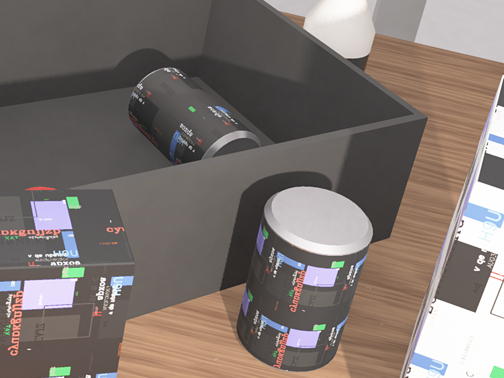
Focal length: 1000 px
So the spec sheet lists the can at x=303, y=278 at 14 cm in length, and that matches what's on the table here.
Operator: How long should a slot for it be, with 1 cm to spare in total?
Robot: 15 cm
